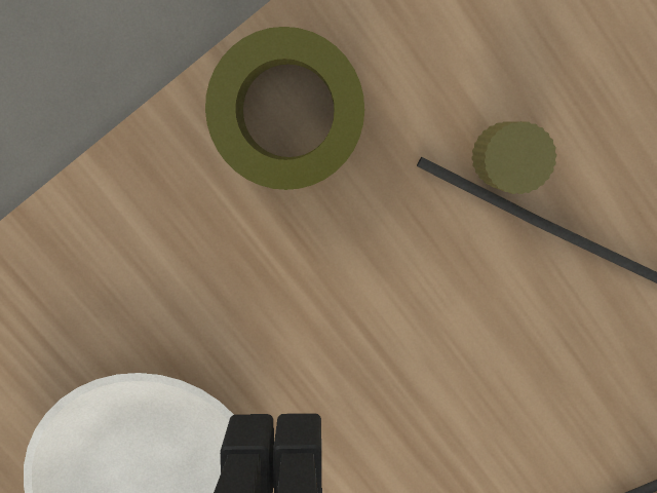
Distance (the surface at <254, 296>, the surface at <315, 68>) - 9 cm
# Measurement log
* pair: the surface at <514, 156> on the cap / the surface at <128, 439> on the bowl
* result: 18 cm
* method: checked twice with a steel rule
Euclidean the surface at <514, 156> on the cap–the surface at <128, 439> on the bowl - 18 cm
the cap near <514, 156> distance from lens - 21 cm
